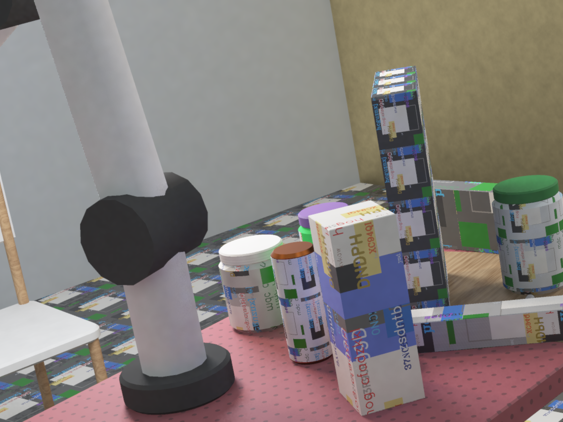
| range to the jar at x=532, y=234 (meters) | 1.47 |
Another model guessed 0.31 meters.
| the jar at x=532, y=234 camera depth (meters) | 1.47 |
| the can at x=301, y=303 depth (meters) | 1.39 |
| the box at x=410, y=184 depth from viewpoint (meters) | 1.42 |
